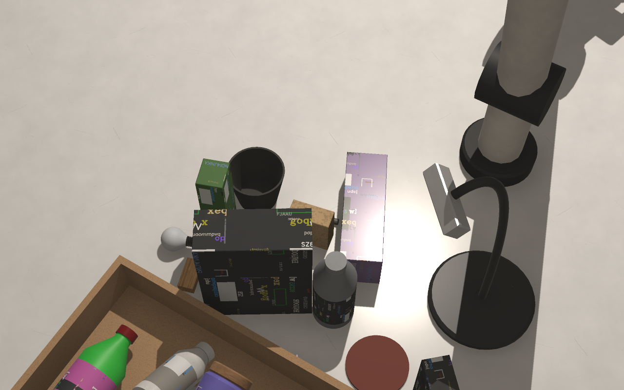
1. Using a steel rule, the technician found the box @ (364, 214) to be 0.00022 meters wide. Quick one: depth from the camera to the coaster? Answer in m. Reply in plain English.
Somewhere near 1.29 meters.
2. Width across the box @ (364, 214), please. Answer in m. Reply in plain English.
Roughly 0.06 meters. The 0.00022 meters figure must have the wrong number or unit.
